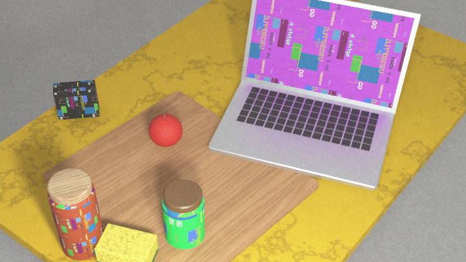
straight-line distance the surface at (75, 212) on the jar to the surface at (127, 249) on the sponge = 107 mm
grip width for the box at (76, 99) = 81 mm
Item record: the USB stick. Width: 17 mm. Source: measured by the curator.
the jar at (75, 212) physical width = 67 mm
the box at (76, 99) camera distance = 1276 mm
